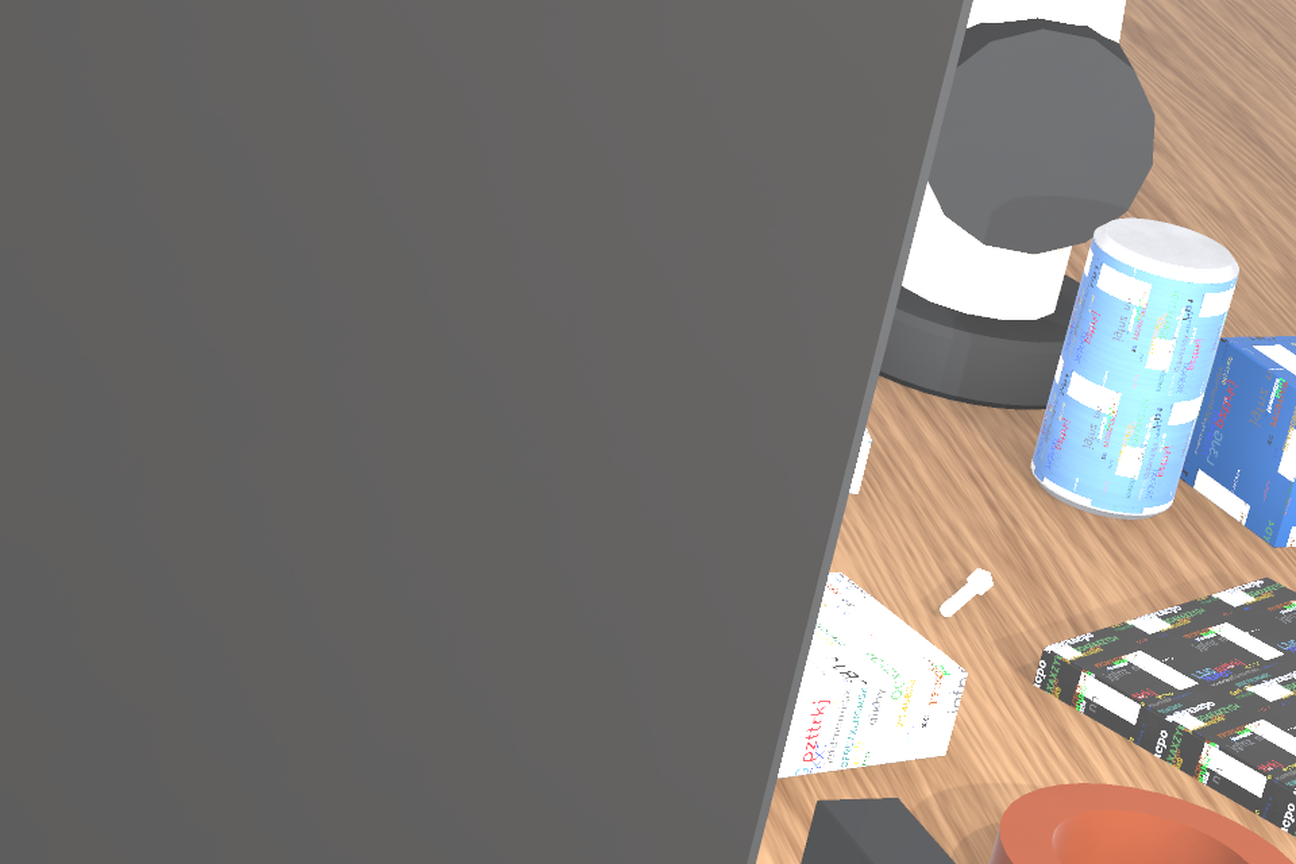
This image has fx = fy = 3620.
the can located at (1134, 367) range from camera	1.59 m
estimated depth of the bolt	1.49 m
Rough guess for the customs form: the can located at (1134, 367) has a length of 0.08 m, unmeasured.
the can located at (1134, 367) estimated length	0.13 m
